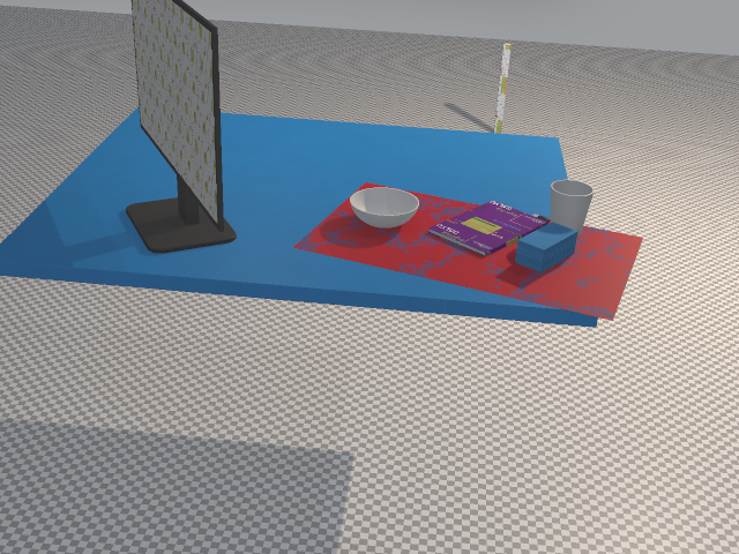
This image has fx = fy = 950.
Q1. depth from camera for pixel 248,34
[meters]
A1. 5.92 meters

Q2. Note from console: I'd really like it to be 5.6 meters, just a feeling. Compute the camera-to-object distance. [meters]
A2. 5.92 meters

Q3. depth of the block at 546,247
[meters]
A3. 1.73 meters

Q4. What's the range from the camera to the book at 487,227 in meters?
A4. 1.88 meters

